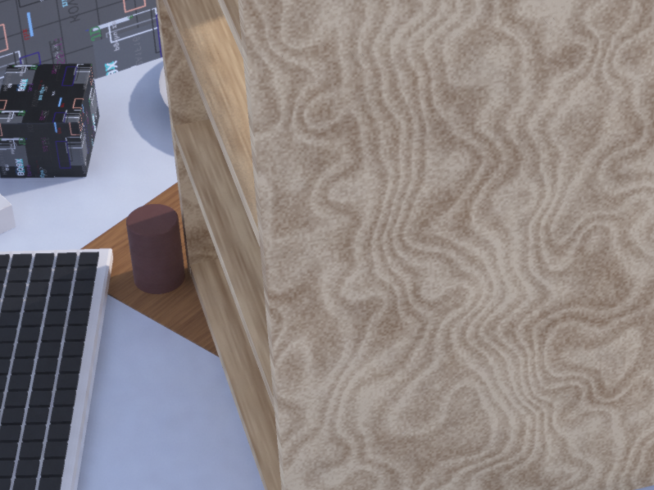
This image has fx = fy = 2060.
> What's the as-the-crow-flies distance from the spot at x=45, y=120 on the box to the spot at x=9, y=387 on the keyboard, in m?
0.3 metres
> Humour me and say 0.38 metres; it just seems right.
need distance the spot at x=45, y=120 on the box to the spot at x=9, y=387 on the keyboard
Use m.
0.3 metres
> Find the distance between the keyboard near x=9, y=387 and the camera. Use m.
1.62 metres
